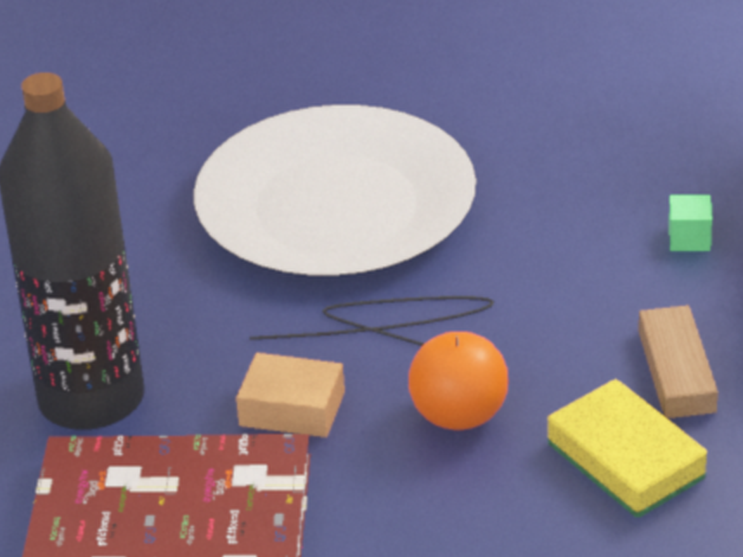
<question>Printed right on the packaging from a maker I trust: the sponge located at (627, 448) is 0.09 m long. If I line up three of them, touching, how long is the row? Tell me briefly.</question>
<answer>Going by the figure you gave, it's 0.27 m.</answer>
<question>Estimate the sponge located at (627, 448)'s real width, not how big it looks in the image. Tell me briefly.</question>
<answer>0.06 m wide.</answer>
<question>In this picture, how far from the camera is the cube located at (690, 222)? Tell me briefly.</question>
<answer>The depth is 1.7 m.</answer>
